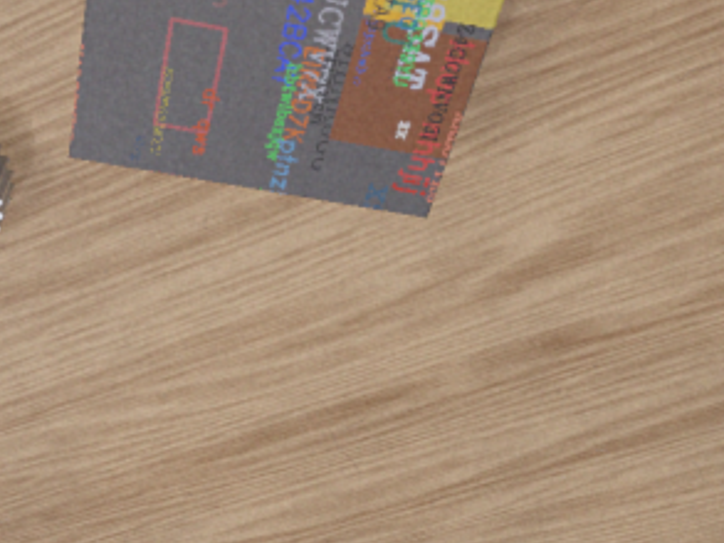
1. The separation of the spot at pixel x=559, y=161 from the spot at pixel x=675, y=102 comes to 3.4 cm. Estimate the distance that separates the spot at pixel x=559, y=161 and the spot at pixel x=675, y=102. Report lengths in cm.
3.4 cm.
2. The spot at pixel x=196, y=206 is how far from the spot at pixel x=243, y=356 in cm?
Approximately 6 cm.
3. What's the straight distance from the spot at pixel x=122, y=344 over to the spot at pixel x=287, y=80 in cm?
Approximately 13.1 cm.
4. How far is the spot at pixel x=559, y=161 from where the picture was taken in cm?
Approximately 28.7 cm.
